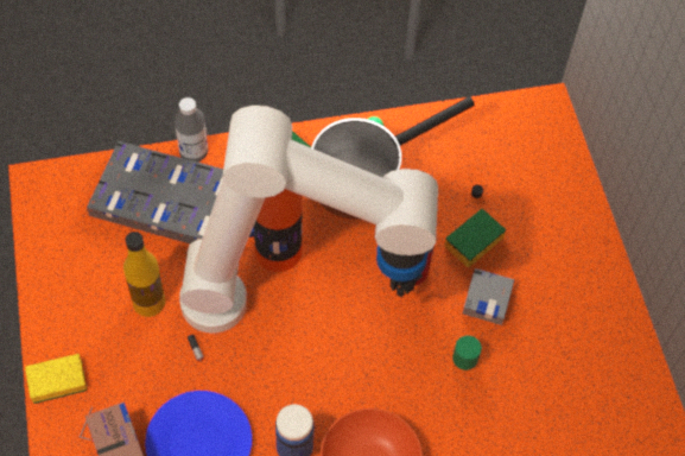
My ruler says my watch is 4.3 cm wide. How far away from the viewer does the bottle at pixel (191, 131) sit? Estimated at 225 cm.
